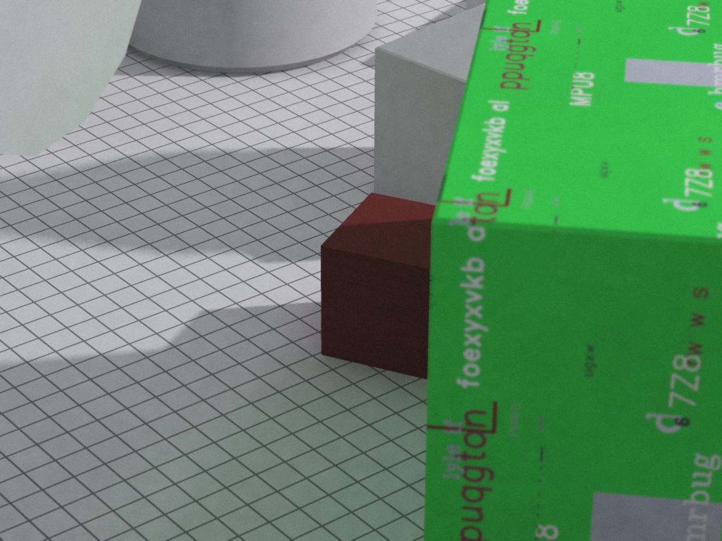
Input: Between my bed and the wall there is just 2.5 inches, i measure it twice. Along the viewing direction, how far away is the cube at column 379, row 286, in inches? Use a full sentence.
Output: The depth of the cube at column 379, row 286 is 22 inches.
